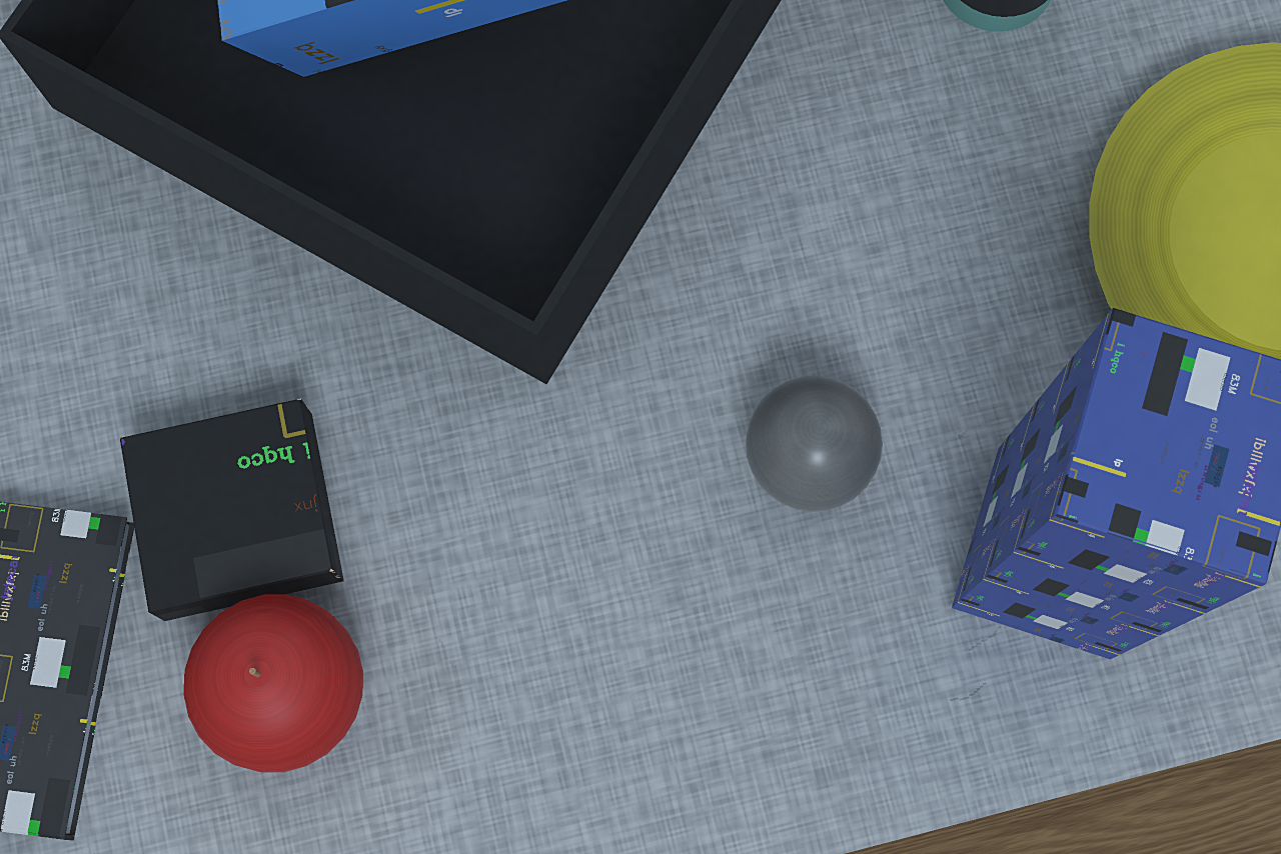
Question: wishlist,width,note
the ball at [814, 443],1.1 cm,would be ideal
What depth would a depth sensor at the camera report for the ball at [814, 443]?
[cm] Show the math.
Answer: Real size ≈ 5.6 cm
Endpoints: (765, 395), (862, 491)
Apparent size = sqrt((862 - 765)^2 + (491 - 395)^2) = 136 px
Focal length ≈ 1860 px
Depth = focal length * real size / apparent size = 1860 * 5.6 / 136 = 76.6 cm
